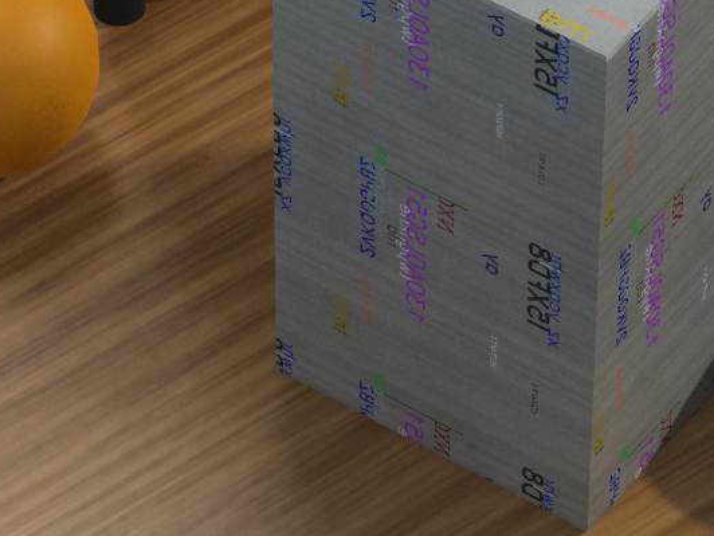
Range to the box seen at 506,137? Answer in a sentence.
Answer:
The box seen at 506,137 sits about 1.52 m away.
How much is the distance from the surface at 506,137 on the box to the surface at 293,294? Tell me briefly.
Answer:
approx 0.11 m
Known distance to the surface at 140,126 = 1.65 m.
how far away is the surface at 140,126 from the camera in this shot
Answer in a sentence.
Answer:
It's 1.65 m.
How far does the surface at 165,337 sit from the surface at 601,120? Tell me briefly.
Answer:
0.19 m
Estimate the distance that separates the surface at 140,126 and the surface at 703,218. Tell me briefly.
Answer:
Straight line: 0.19 m.
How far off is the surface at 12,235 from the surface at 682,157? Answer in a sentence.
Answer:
It comes to 0.21 m.
